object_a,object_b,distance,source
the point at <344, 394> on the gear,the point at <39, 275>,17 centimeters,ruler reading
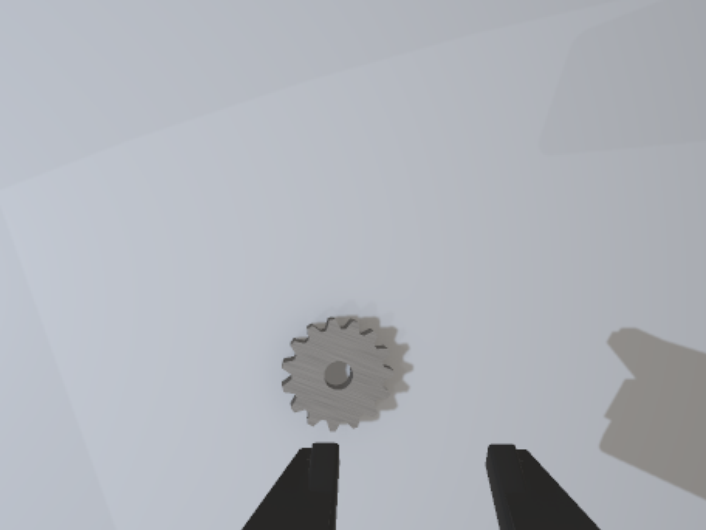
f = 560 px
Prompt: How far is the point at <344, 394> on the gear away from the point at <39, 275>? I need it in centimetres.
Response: 17 centimeters.

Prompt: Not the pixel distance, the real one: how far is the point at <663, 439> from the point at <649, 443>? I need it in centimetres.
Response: 1 centimeter.

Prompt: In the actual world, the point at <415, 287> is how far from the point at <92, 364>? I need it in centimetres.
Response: 18 centimeters.

